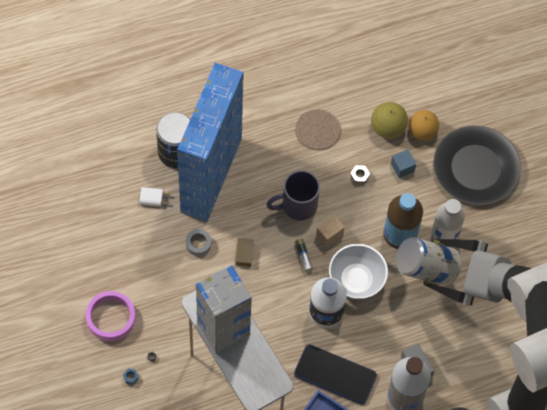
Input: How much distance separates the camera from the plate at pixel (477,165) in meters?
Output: 3.63 metres
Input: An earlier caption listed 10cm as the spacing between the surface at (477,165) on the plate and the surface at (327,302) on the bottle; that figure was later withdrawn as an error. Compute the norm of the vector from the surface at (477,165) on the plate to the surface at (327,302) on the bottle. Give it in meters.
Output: 0.47 metres
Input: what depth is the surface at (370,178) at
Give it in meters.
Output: 3.61 metres
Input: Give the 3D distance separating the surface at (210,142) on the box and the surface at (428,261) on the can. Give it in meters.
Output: 0.47 metres
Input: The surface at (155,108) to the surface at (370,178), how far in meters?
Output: 0.46 metres
